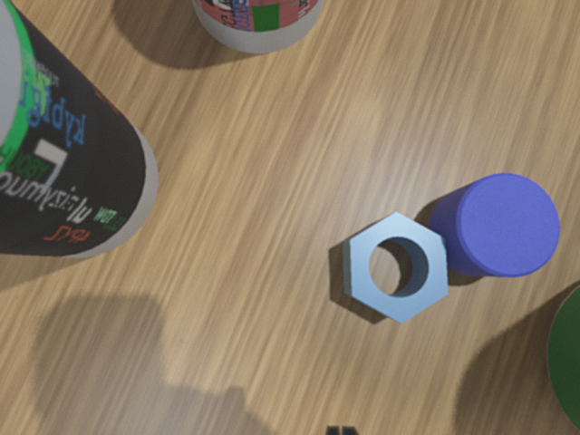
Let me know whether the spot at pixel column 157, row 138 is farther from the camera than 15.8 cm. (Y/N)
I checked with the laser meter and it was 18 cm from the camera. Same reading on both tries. Y
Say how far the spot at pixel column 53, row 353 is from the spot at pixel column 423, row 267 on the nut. 15.3 cm
